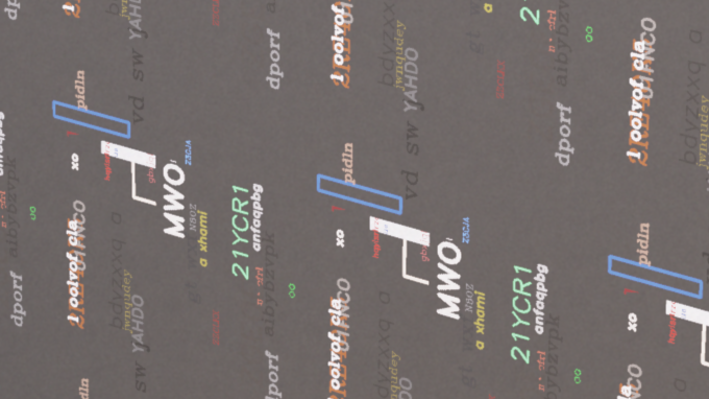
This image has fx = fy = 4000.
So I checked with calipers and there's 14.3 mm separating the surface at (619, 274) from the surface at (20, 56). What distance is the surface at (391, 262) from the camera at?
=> 75.1 cm
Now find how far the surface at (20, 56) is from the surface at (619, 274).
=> That 14.3 mm doesn't fit this picture. I'd estimate 14.3 cm.
